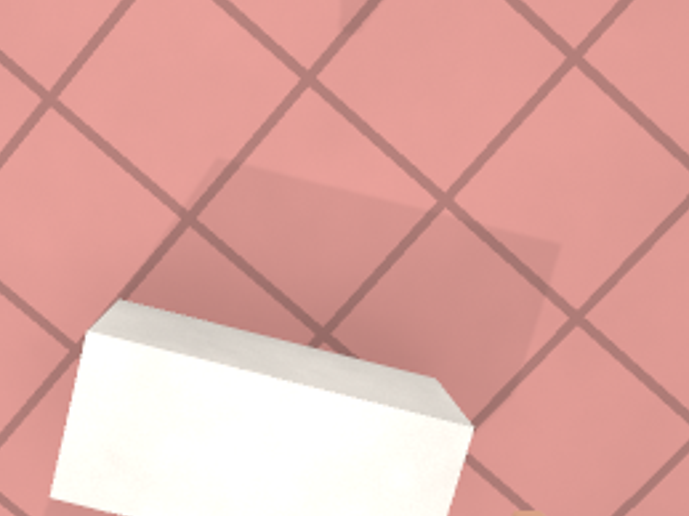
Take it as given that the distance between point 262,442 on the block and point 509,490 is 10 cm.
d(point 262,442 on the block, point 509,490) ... 10 cm
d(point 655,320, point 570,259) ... 3 cm
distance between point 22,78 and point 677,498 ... 25 cm
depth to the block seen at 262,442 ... 21 cm
